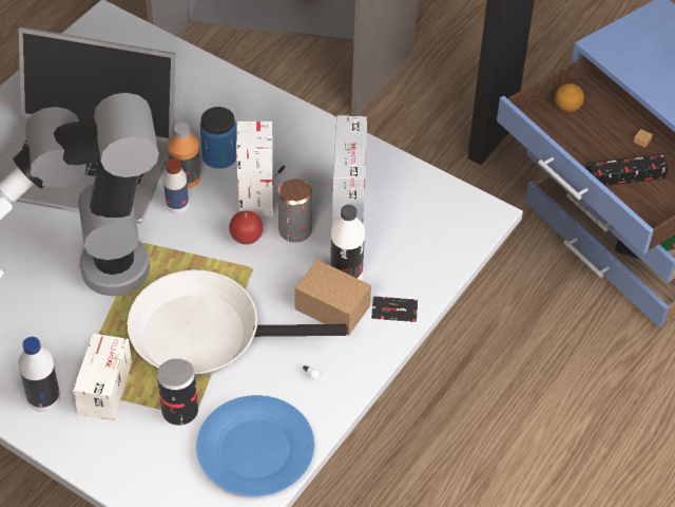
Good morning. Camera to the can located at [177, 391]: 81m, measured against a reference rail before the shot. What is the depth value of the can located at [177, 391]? It looks closer to 2.65m, so I'd double-check that 81m.
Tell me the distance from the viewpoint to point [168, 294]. 2.9m.
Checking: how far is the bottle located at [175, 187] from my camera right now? 2.99m.
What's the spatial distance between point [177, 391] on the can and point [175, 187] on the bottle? 0.5m.
